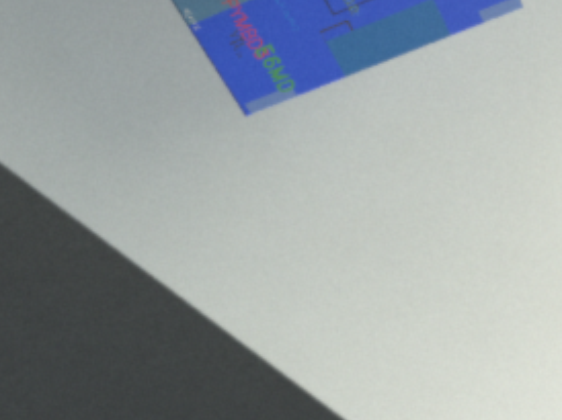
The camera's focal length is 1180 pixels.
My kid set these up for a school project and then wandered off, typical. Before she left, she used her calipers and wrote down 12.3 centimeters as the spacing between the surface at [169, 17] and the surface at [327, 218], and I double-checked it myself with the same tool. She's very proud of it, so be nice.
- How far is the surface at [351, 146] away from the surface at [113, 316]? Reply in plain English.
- The distance from the surface at [351, 146] to the surface at [113, 316] is 175 centimeters.
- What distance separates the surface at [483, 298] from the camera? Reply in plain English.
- The range from the camera to the surface at [483, 298] is 55.5 centimeters.
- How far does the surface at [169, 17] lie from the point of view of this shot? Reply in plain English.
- In camera coordinates, the surface at [169, 17] has a depth of 45 centimeters.
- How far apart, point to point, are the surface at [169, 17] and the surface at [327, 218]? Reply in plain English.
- Measured point to point, the surface at [169, 17] and the surface at [327, 218] are 12.3 centimeters apart.
